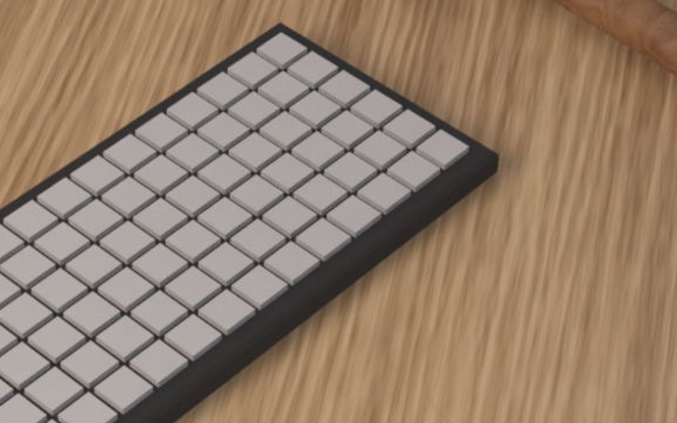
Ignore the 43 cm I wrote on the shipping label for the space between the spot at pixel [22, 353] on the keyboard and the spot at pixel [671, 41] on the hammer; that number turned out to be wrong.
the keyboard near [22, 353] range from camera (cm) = 91
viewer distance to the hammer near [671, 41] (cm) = 105
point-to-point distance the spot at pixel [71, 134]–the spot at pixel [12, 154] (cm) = 3
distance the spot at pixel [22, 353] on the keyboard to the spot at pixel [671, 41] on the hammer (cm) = 33
